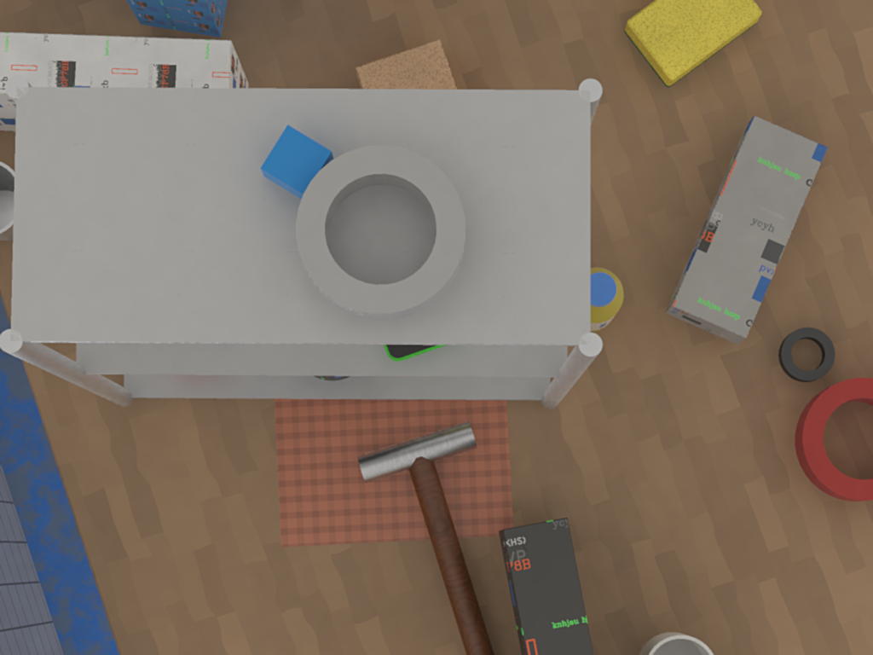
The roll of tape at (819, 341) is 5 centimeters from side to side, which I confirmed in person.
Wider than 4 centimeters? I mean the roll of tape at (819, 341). yep
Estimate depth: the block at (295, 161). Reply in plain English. Measured from the camera, the block at (295, 161) is 150 centimeters away.
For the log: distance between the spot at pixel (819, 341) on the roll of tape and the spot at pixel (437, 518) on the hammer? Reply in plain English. As the crow flies, the spot at pixel (819, 341) on the roll of tape to the spot at pixel (437, 518) on the hammer is 37 centimeters.
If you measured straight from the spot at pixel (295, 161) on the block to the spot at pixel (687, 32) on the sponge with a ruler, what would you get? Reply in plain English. A string stretched from the spot at pixel (295, 161) on the block to the spot at pixel (687, 32) on the sponge would measure 67 centimeters.
